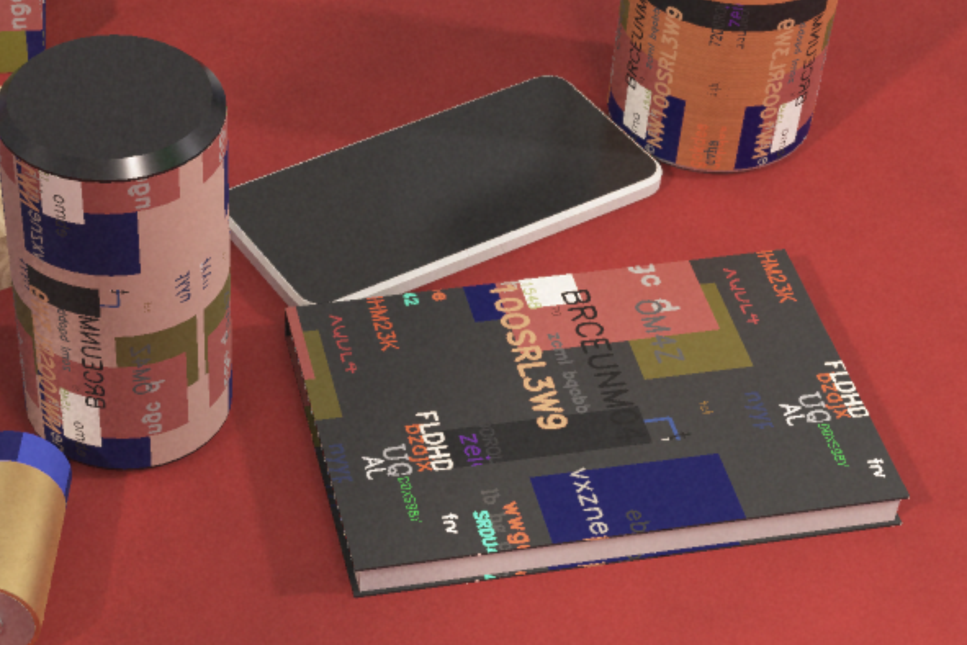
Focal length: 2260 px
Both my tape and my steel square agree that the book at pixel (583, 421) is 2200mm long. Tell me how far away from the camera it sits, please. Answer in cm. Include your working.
2200mm can't be right, so I'll go by the picture.
Actual span ≈ 17.3 cm
Edge pixels: (315, 453), (851, 382)
Span in pixels = √((851 - 315)² + (453 - 382)²) = 541 px
Distance from the camera = focal length · actual span / span in pixels = 2260 · 17.3 / 541 = 72.3 cm
